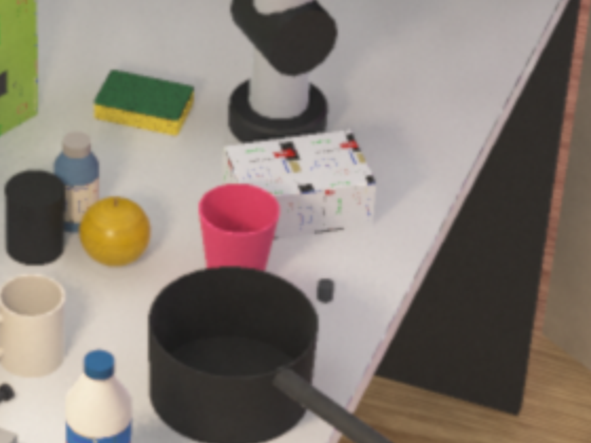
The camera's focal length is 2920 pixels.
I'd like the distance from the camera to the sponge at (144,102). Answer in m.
3.28

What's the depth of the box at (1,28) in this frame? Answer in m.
3.17

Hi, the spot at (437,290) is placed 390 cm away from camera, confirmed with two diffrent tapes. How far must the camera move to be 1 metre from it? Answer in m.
2.9

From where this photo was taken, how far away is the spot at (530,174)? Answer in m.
3.73

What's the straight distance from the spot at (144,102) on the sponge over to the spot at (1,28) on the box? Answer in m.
0.2

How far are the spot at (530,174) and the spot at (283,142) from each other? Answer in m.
0.66

